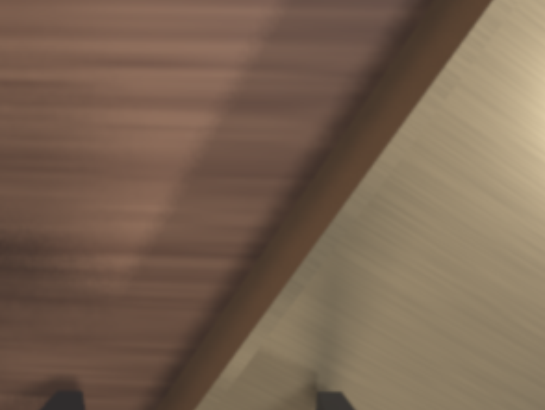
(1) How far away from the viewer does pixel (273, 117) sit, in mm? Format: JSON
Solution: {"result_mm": 101}
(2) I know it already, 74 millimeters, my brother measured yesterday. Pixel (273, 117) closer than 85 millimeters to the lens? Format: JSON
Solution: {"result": true}
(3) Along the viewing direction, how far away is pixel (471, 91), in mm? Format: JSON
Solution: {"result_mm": 71}
